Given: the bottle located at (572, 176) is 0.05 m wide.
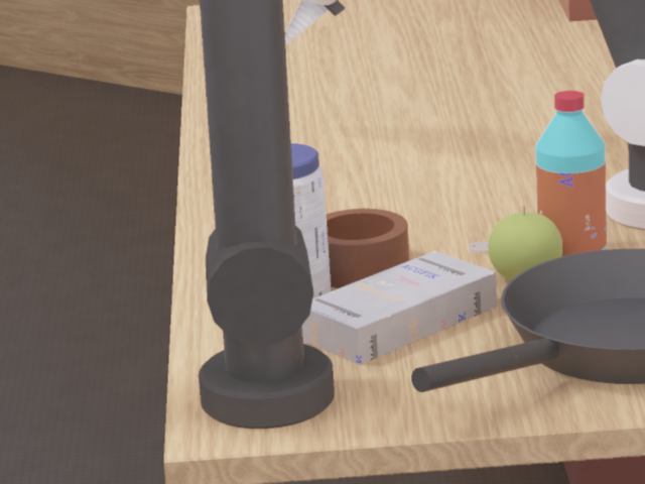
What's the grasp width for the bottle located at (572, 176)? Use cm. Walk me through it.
Real size = 5.0 cm, as given
There's nothing to calculate: the width is 5.0 cm.
